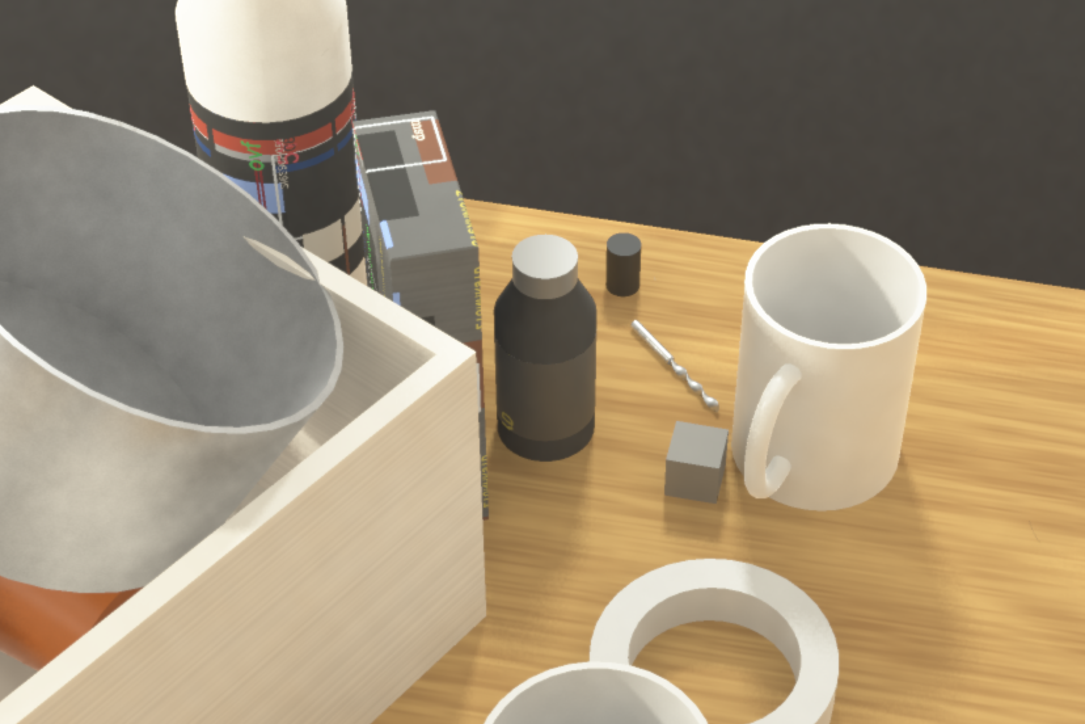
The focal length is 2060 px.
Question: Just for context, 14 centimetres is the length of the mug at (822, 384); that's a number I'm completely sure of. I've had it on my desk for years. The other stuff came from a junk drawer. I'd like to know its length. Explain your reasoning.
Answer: Actual size ≈ 14.0 cm (your figure)
There's nothing to calculate: the length is 14.0 cm.
